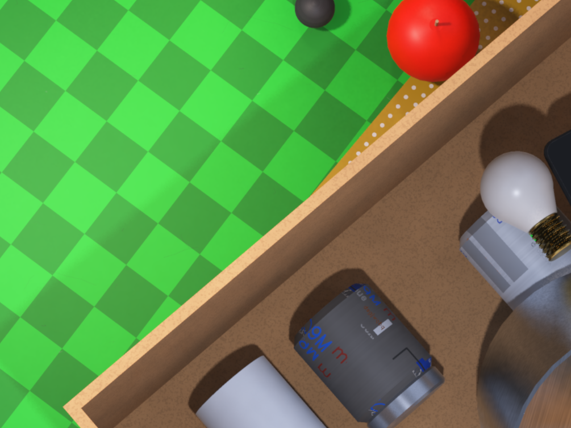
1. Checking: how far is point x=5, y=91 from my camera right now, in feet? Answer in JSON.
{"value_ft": 6}
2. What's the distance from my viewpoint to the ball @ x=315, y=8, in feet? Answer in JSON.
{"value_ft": 6}
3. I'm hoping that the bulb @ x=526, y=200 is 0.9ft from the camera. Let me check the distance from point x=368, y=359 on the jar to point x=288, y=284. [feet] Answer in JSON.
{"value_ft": 0.4}
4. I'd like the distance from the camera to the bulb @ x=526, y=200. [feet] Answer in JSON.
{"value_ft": 5.6}
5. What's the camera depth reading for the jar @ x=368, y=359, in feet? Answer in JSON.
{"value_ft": 5.7}
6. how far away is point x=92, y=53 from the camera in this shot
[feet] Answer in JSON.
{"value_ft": 6}
